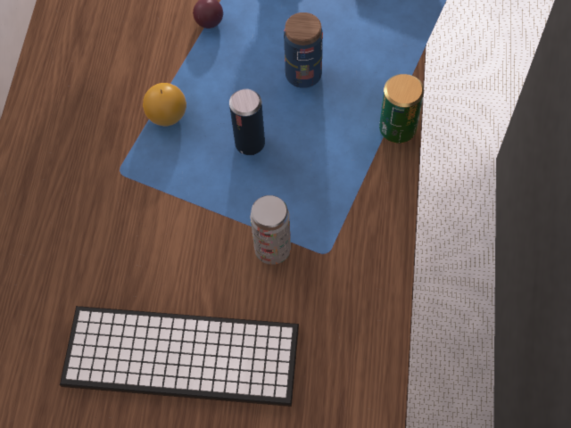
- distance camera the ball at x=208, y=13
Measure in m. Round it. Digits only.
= 1.6
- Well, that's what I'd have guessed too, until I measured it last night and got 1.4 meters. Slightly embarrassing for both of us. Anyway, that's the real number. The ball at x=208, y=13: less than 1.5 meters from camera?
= Yes
